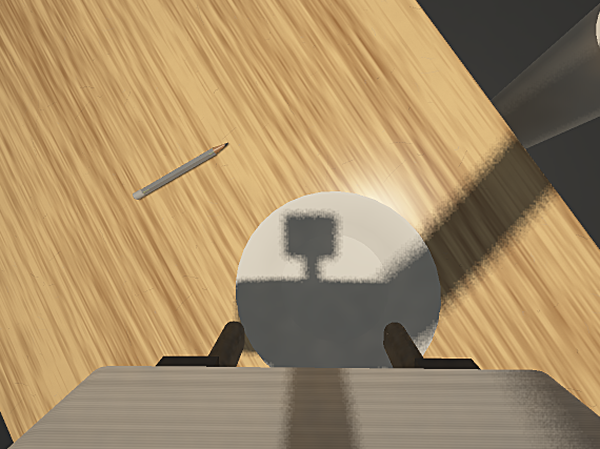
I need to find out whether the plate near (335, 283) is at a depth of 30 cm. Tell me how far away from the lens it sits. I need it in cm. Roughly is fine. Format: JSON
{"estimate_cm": 26}

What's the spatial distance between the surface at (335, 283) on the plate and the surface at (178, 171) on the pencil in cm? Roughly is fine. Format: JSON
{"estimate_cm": 20}

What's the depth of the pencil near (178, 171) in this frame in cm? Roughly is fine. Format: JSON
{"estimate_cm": 28}

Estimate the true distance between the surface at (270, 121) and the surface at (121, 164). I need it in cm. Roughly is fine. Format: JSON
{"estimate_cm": 18}

